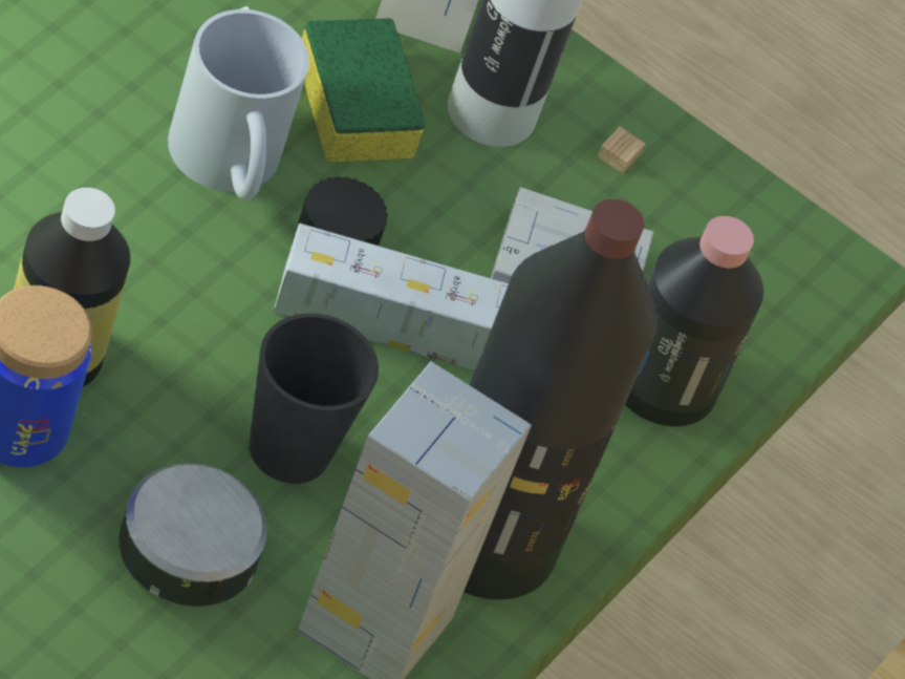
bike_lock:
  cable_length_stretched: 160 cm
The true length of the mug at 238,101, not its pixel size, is 12 cm.
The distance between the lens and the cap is 275 cm.
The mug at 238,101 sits 271 cm from the camera.
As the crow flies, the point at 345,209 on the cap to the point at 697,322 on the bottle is 25 cm.
